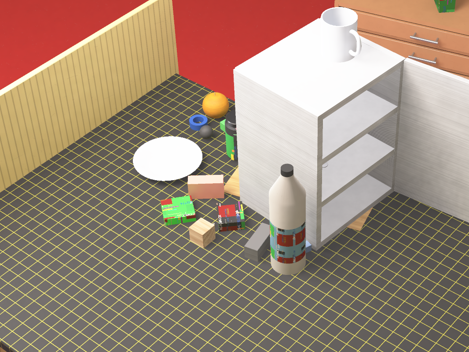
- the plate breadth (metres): 0.19
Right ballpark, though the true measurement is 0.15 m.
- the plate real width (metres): 0.15
